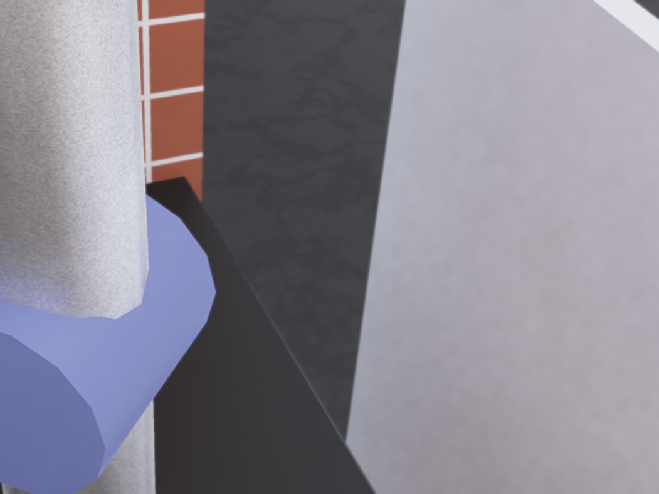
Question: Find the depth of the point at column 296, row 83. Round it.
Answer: That's 260 cm.

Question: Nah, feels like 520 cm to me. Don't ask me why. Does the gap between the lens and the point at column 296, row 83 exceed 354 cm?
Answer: No.

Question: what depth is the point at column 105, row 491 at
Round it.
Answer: I'd estimate 37 cm.

